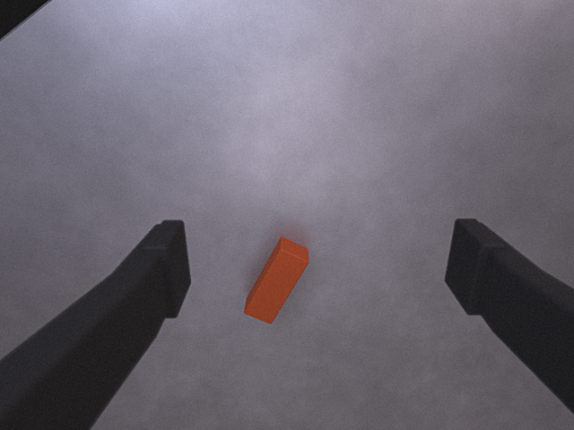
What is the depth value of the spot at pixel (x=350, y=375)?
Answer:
41.3 cm.
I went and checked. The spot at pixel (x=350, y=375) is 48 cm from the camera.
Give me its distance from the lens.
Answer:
48 cm.
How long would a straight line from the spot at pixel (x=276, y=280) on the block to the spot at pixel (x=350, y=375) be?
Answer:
18.2 cm.
